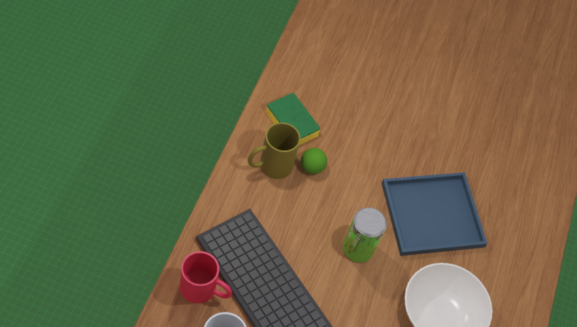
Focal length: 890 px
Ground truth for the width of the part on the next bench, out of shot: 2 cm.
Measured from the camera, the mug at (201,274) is 176 cm away.
